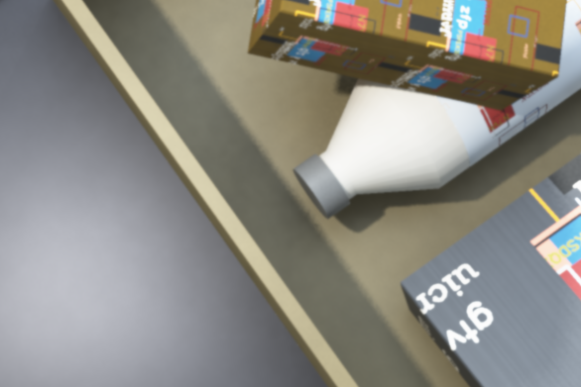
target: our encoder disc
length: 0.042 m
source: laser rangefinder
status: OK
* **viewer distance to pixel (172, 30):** 0.688 m.
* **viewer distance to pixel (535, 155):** 0.672 m.
